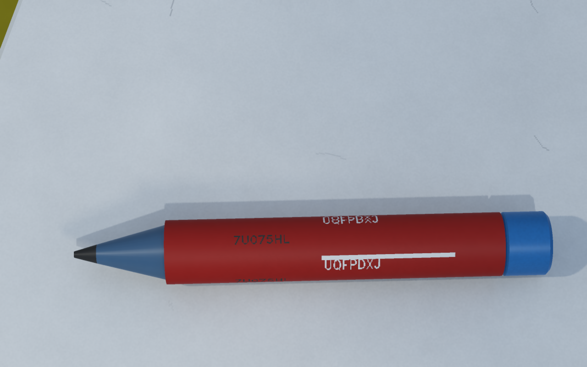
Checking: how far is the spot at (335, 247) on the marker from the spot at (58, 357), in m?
around 0.085 m
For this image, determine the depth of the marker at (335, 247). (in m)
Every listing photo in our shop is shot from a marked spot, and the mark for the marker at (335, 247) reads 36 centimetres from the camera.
0.36 m
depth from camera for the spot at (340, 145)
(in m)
around 0.391 m
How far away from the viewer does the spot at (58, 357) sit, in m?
around 0.366 m
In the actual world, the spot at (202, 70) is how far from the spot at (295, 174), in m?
around 0.045 m
